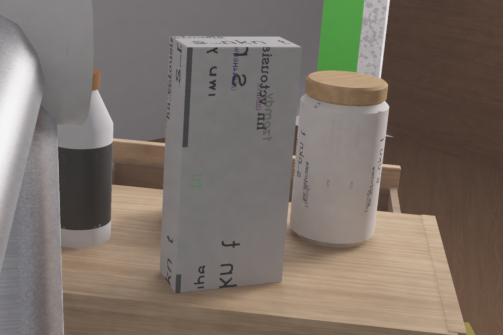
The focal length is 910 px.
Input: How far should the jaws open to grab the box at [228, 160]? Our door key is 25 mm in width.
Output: Just about 92 mm.
